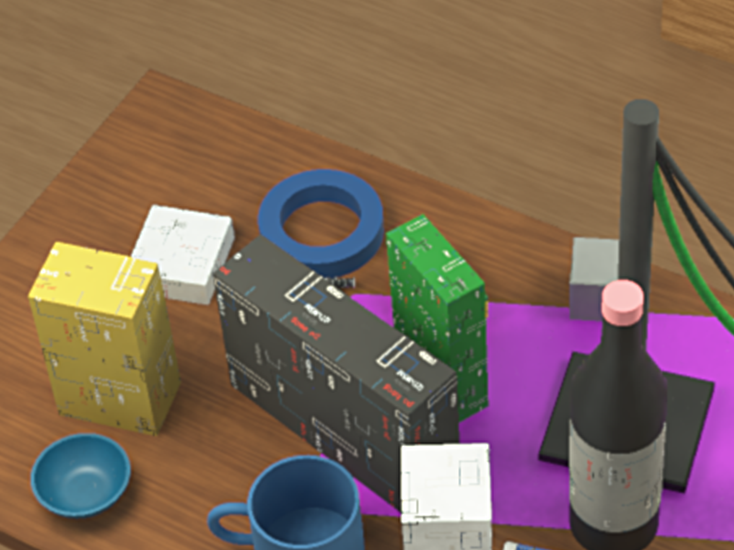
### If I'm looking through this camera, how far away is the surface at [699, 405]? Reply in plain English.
The z-distance from the camera to the surface at [699, 405] is 6.7 ft.

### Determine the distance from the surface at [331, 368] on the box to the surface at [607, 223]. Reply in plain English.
Measured point to point, the surface at [331, 368] on the box and the surface at [607, 223] are 4.8 ft apart.

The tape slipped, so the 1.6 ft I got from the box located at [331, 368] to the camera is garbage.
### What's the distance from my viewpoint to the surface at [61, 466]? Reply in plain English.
The depth of the surface at [61, 466] is 6.8 ft.

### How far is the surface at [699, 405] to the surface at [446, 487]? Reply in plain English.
In the real scene, the surface at [699, 405] and the surface at [446, 487] are separated by 1.1 ft, point to point.

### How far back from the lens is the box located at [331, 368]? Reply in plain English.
The camera is separated from the box located at [331, 368] by 6.4 ft.

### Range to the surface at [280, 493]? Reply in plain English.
In camera coordinates, the surface at [280, 493] has a depth of 6.6 ft.

